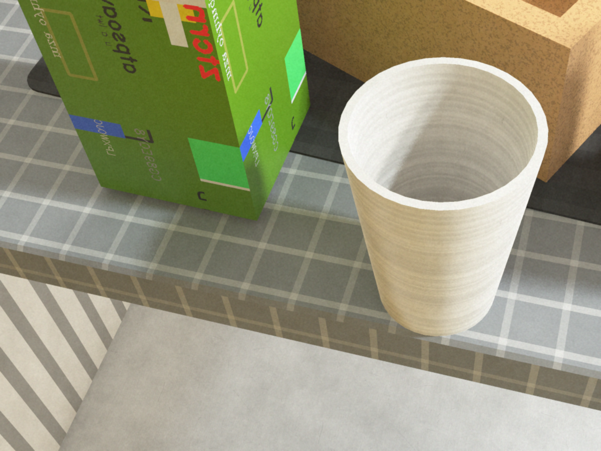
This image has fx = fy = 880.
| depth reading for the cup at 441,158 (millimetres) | 328 |
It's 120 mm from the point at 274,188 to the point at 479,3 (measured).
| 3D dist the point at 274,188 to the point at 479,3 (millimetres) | 120 |
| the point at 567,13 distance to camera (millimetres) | 332 |
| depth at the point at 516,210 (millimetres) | 280 |
